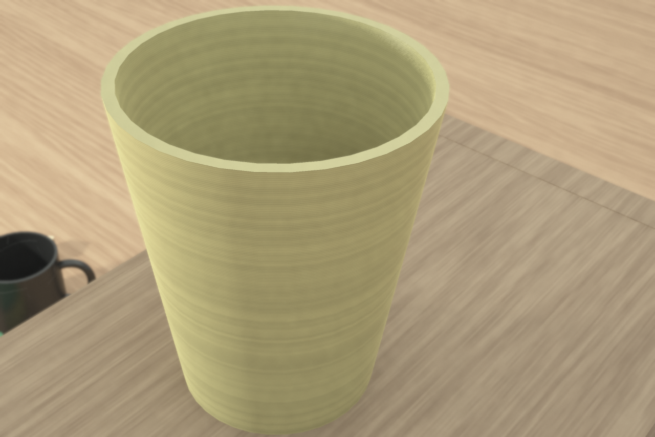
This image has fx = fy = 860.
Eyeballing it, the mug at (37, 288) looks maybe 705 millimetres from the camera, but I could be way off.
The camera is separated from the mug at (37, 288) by 938 millimetres.
